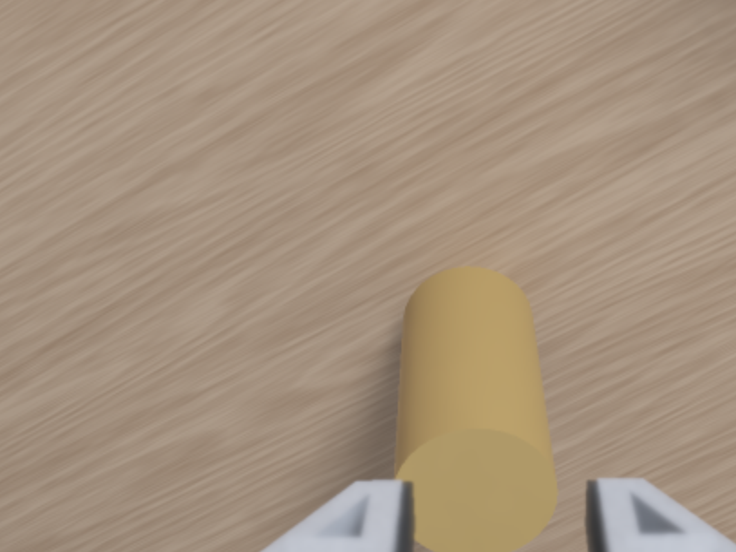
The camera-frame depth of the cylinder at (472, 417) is 0.229 meters.
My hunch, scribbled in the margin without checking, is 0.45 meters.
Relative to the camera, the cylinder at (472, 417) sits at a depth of 0.229 meters.
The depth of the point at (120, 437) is 0.316 meters.
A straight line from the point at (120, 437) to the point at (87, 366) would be 0.023 meters long.
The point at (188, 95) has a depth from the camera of 0.268 meters.
